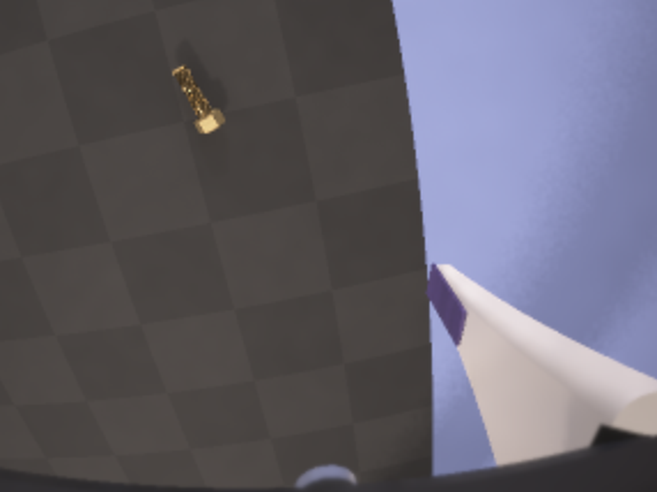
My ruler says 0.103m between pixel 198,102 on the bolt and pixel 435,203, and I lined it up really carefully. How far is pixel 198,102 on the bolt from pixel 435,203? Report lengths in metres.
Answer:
0.103
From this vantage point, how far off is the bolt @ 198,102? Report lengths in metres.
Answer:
0.184
